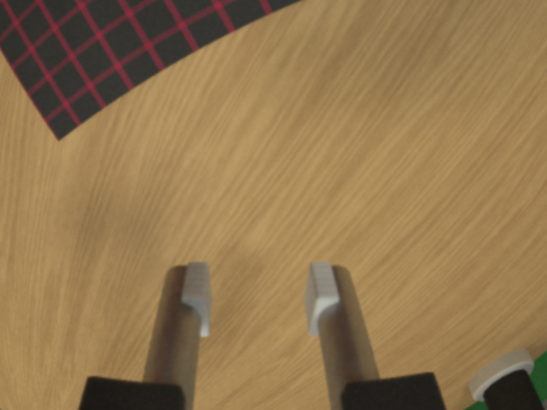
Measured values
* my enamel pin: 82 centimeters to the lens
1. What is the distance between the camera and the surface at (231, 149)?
17.7 centimeters
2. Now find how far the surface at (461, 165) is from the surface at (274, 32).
13.2 centimeters
